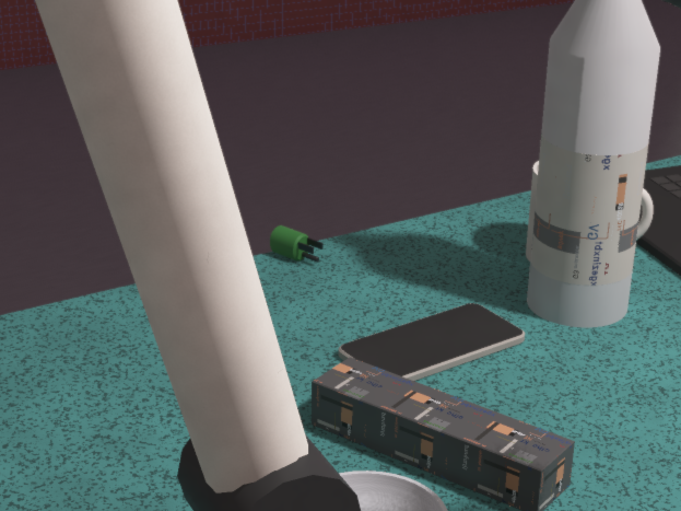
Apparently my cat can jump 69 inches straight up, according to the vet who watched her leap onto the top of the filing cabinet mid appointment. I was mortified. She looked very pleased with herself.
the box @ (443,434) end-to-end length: 7.9 inches
